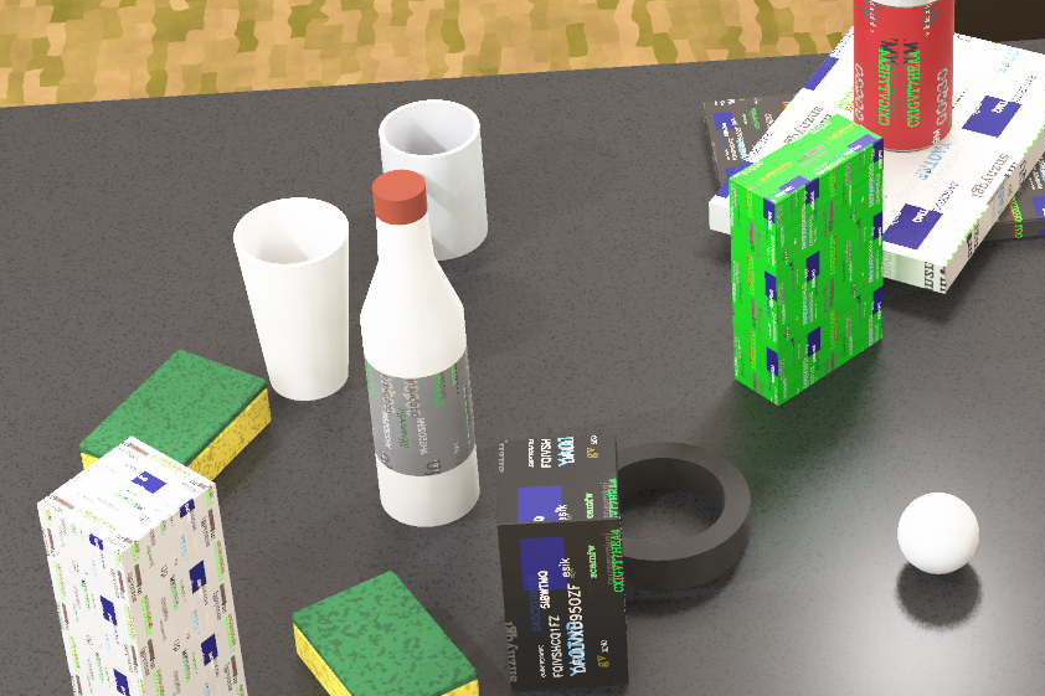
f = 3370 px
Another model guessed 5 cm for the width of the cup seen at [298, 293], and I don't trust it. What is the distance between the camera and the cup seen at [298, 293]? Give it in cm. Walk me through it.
Actual size ~ 6.1 cm
Opposite edges: (248, 298), (348, 298)
Apparent size = 348 - 248 = 100 px
Distance = focal length * actual size / apparent size = 3370 * 6.1 / 100 = 205.6 cm
